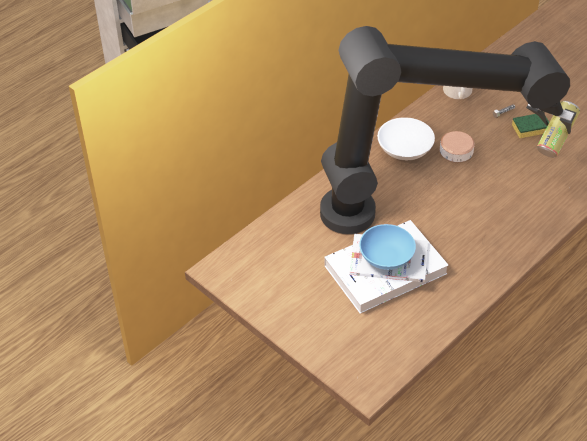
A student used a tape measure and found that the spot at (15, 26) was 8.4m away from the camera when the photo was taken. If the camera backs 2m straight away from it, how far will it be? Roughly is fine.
10.4m
